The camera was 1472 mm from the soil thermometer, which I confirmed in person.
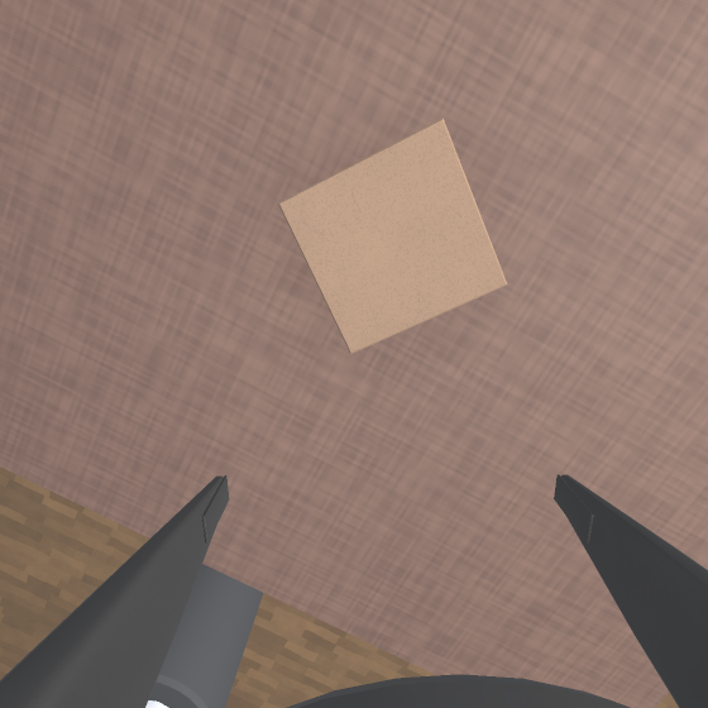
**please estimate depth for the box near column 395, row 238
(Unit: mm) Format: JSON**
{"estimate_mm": 196}

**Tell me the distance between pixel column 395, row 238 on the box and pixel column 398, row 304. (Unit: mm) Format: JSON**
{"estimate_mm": 30}

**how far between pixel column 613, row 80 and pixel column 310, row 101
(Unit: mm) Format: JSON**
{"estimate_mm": 144}

